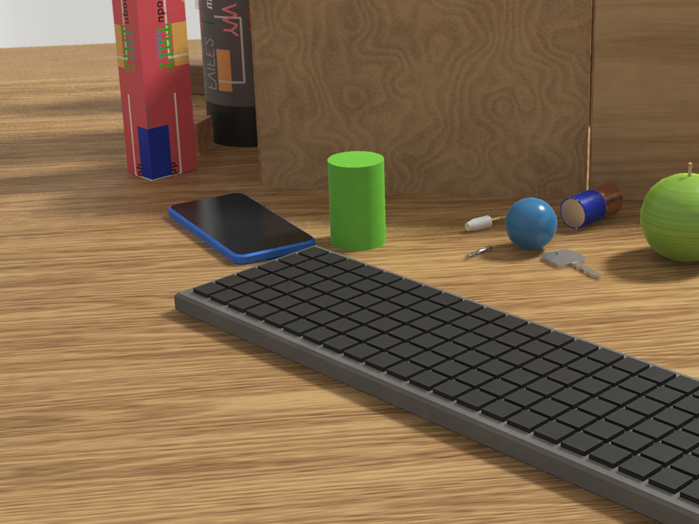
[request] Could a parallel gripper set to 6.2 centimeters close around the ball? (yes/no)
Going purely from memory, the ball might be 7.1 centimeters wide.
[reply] Yes.
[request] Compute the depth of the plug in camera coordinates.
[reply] 110.5 centimeters.
